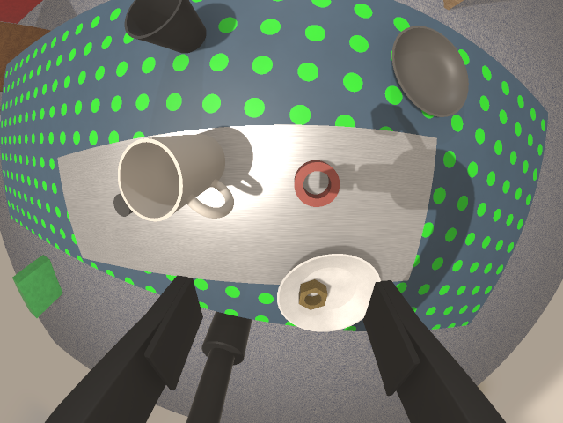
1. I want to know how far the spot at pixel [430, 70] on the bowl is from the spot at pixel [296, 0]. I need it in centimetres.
19.3
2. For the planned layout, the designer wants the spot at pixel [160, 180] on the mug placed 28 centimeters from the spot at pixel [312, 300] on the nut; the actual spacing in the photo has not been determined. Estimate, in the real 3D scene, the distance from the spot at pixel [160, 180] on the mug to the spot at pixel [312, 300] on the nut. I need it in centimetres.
26.4
